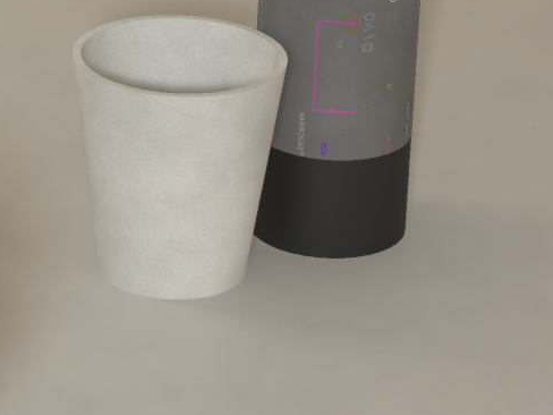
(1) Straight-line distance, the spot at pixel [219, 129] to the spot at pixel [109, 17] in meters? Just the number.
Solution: 0.29
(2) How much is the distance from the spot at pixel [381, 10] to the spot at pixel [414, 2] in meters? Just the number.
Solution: 0.02
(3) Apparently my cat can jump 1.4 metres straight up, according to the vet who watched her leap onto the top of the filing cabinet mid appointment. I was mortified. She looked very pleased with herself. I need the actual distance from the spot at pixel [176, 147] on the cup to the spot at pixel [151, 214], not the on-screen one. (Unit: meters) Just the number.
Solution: 0.03
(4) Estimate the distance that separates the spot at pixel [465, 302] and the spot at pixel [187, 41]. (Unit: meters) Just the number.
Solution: 0.14
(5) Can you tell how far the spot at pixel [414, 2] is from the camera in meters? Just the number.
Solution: 1.55
